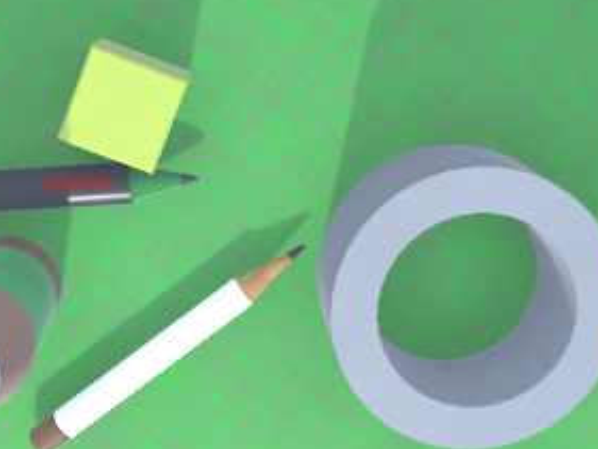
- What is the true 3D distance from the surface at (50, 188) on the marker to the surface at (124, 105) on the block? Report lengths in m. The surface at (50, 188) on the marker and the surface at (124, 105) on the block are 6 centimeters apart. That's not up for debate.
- 0.06 m
